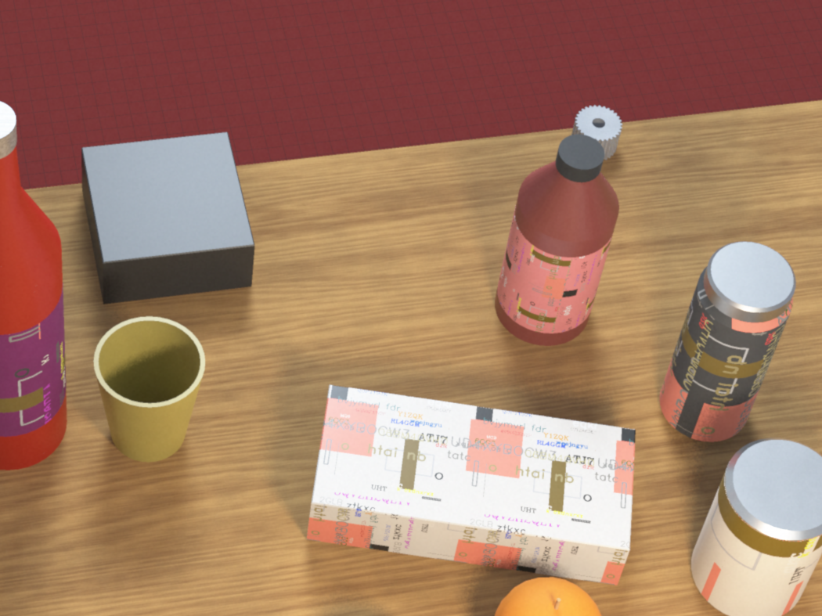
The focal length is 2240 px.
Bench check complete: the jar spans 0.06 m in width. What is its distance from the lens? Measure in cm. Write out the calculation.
Physical size = 6.0 cm (as stated)
Endpoints: (683, 326), (772, 357)
Size in pixels = sqrt((772 - 683)**2 + (357 - 326)**2) = 94 px
Distance = focal length * physical size / size in pixels = 2240 * 6.0 / 94 = 143.0 cm
